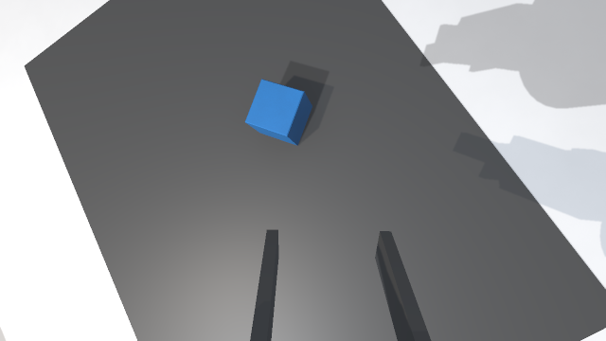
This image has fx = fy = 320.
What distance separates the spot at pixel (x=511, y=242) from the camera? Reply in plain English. About 9.4 inches.
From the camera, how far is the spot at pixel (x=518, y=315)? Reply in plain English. Depth: 9.1 inches.
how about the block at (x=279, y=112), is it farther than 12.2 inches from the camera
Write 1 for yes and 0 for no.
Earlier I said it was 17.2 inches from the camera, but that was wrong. 0
